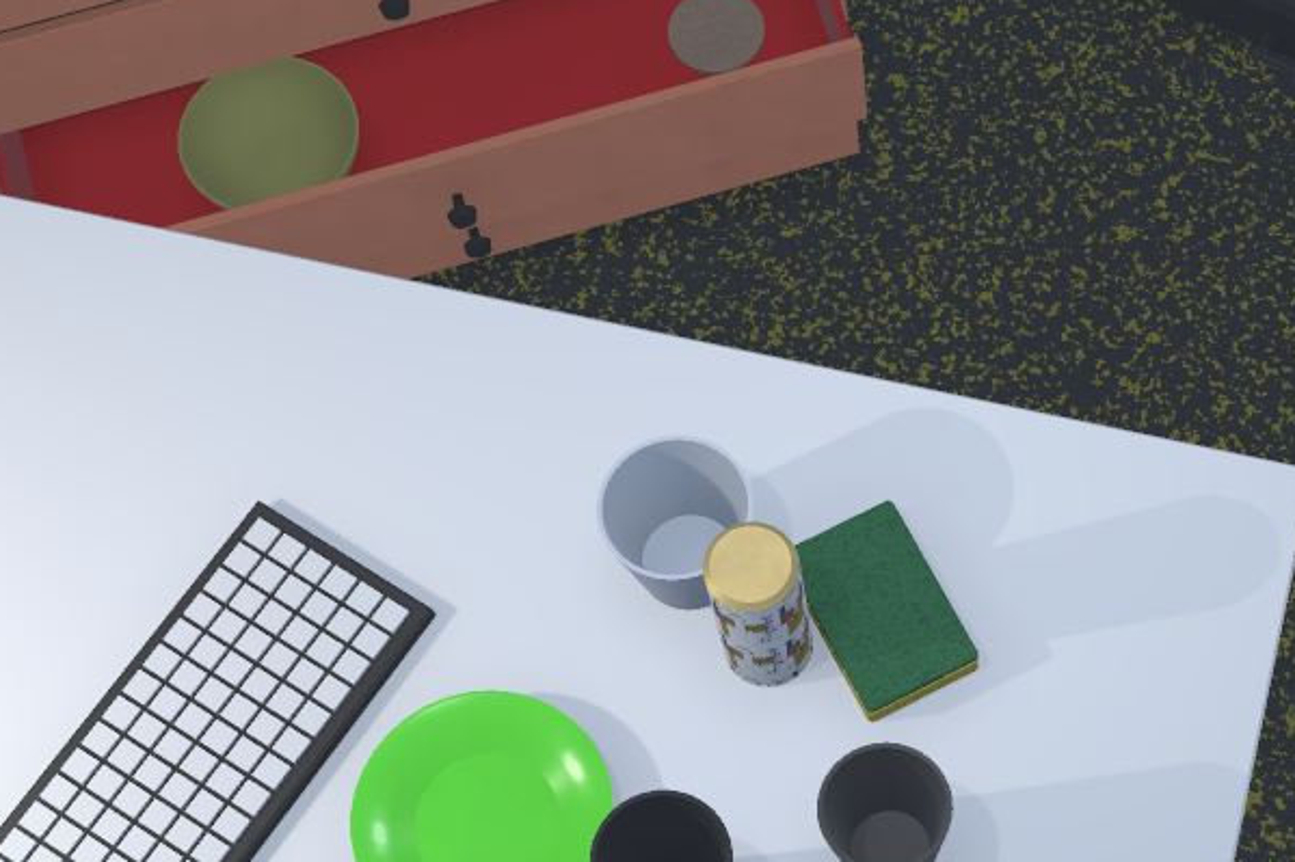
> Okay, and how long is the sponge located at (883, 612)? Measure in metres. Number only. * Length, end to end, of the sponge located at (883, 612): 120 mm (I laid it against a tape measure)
0.12
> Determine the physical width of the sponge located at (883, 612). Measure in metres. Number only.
0.08
